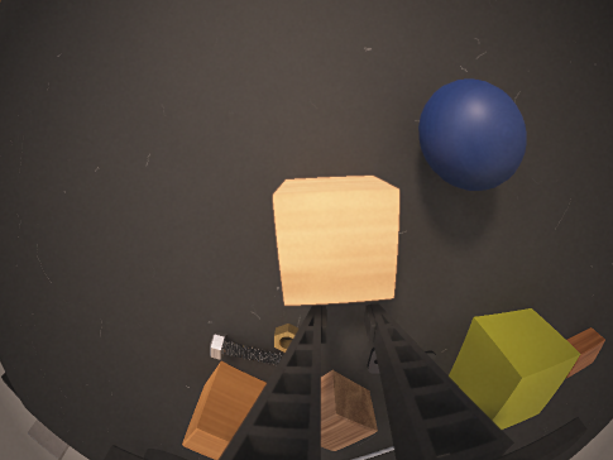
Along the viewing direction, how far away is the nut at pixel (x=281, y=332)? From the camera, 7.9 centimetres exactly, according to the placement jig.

7.9 centimetres.

